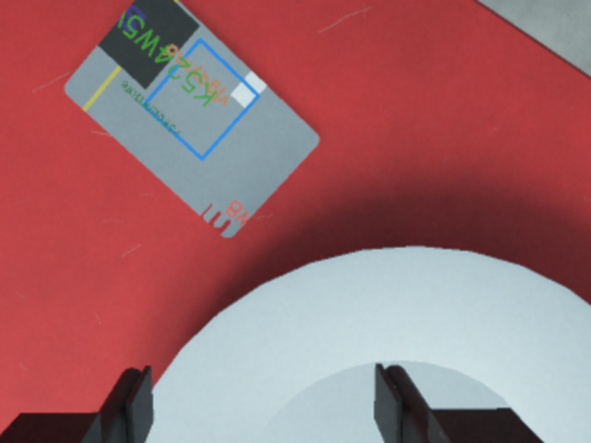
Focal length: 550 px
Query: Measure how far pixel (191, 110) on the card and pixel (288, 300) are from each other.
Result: Going straight from pixel (191, 110) on the card to pixel (288, 300) covers 8.2 cm.
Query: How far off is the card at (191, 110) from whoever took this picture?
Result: Seen from the camera, the card at (191, 110) lies at a depth of 21 cm.
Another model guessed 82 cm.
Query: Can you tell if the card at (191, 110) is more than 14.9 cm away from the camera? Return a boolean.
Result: true
